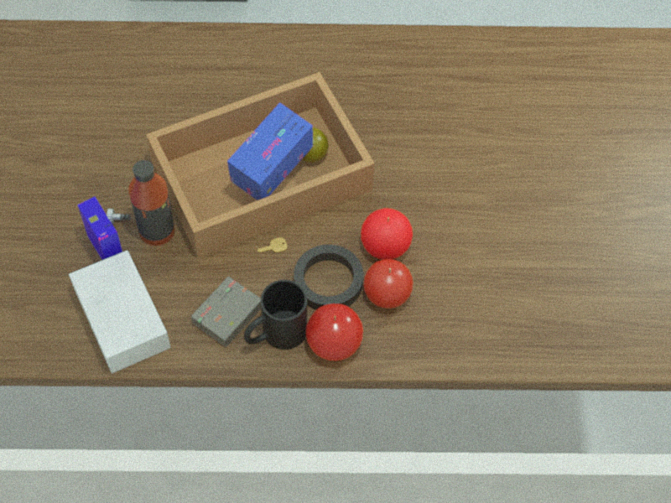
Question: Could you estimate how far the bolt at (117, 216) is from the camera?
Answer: Around 176 centimetres

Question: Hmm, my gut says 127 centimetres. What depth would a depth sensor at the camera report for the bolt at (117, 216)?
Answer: Around 176 centimetres

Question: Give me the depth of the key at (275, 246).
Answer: Around 175 centimetres

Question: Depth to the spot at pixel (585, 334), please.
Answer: Around 168 centimetres

